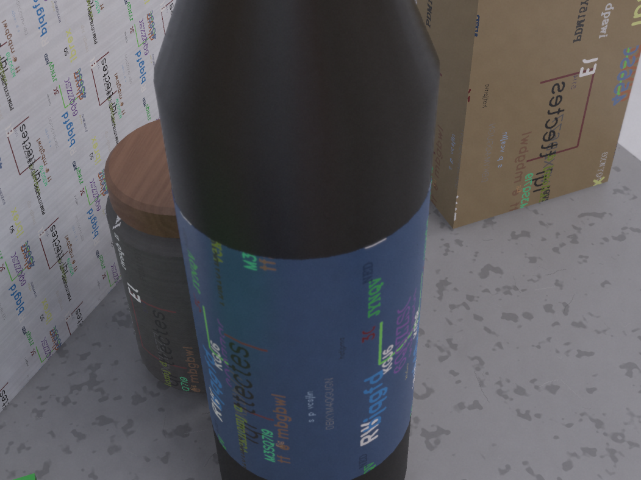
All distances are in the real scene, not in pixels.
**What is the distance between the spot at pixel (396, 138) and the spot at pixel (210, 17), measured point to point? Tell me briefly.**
Roughly 0.053 meters in a straight line.

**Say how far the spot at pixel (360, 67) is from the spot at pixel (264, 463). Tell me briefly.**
Just about 0.155 meters.

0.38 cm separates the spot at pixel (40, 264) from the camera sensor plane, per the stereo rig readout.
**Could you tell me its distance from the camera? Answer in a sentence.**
0.38 cm can't be right. It looks like about 0.379 meters.

